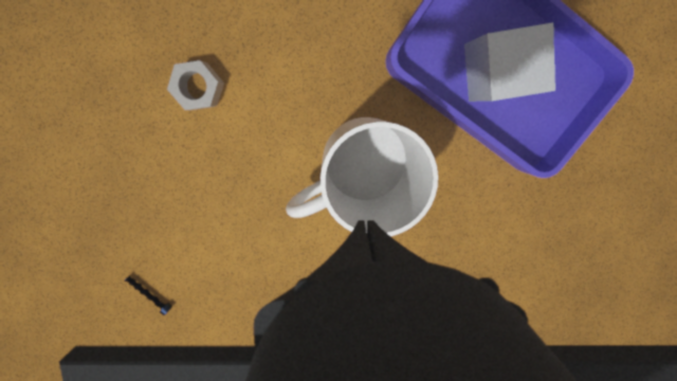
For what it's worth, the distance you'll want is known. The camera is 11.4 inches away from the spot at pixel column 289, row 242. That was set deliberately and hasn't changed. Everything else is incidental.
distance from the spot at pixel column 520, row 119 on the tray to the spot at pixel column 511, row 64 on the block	2.3 inches
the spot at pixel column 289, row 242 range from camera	11.4 inches
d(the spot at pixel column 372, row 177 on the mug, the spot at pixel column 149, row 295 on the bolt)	7.6 inches
